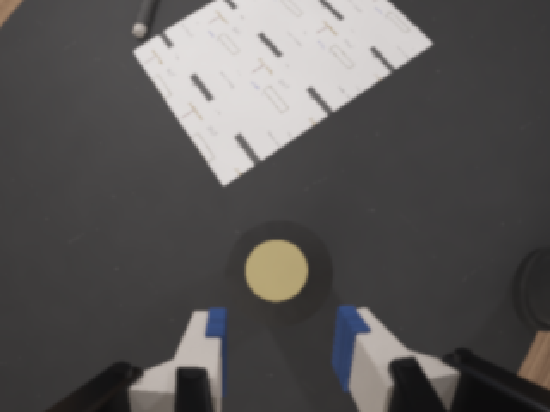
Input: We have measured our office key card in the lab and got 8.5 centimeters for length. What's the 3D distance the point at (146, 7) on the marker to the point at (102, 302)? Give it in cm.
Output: 35.5 centimeters
